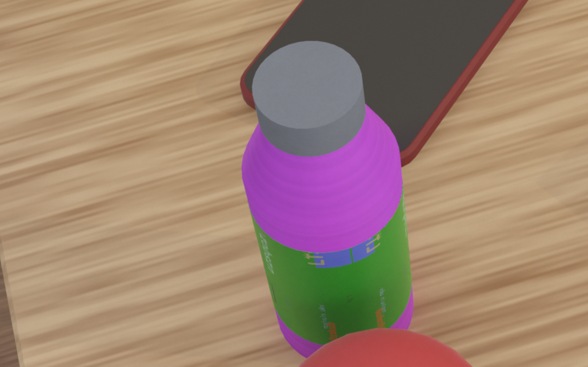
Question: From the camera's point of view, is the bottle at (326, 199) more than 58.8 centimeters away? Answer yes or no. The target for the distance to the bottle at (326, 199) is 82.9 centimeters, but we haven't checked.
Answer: no

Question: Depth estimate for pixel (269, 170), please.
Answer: roughly 41.4 centimeters

